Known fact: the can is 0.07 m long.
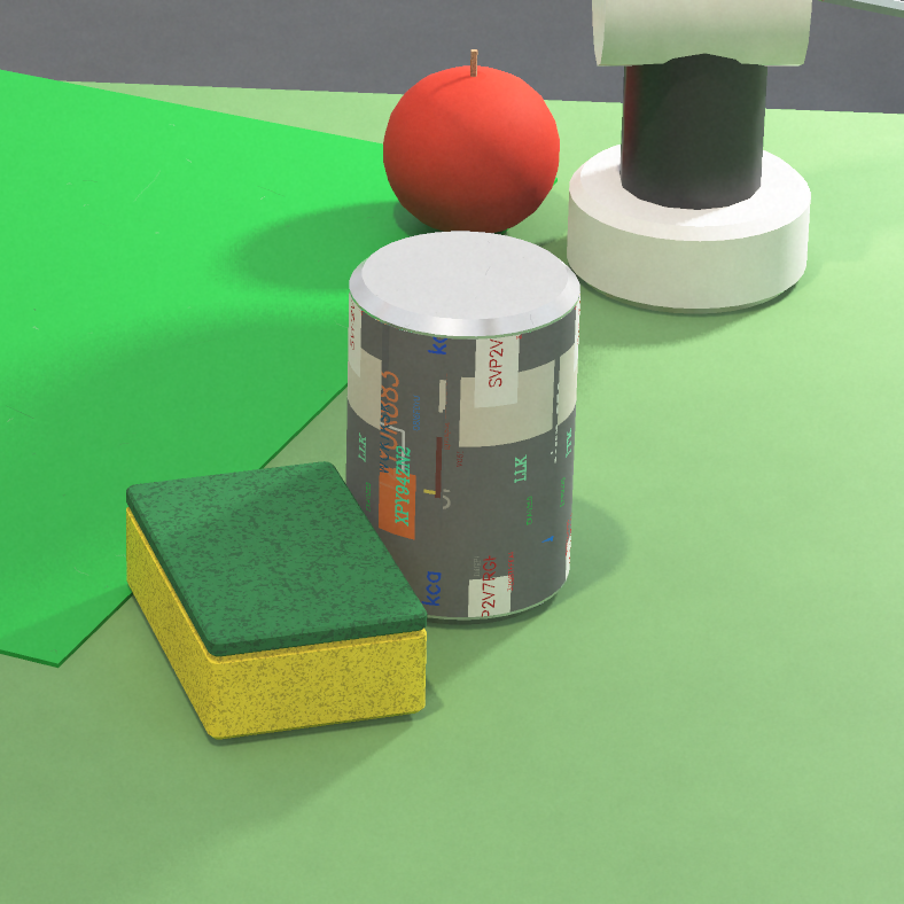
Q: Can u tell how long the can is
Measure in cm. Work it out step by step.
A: Physical size = 7.0 cm (your figure)
There's nothing to calculate: the length is 7.0 cm.
